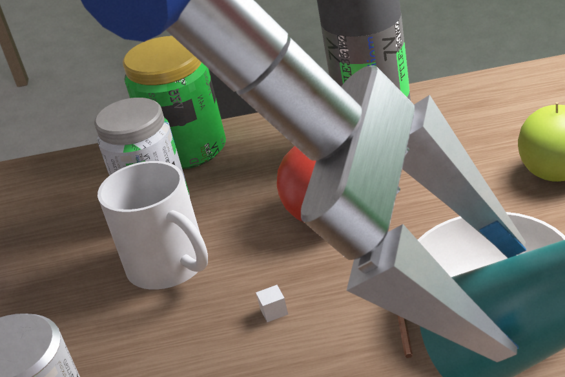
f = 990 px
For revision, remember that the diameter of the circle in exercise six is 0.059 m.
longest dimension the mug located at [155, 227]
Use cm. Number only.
11.4

